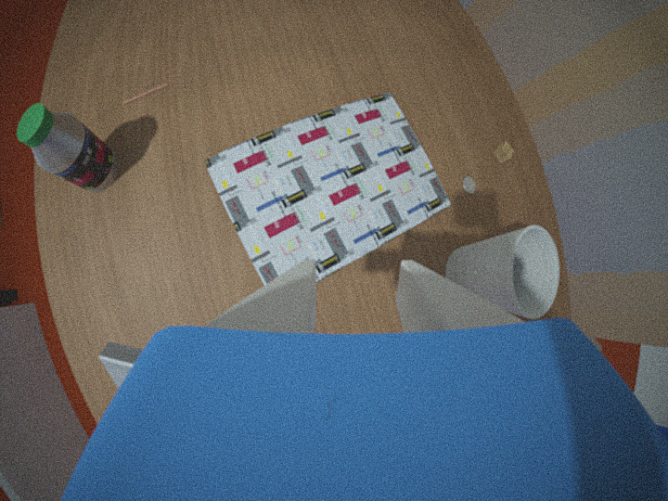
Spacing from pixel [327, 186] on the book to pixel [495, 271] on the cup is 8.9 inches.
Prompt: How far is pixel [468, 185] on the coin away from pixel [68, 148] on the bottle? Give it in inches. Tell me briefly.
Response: It comes to 21.3 inches.

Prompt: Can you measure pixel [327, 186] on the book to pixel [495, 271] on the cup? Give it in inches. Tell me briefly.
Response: It's 8.9 inches.

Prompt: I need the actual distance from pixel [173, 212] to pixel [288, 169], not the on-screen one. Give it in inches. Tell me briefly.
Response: I get 6.1 inches.

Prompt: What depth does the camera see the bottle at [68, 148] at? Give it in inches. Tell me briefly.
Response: Depth: 7 inches.

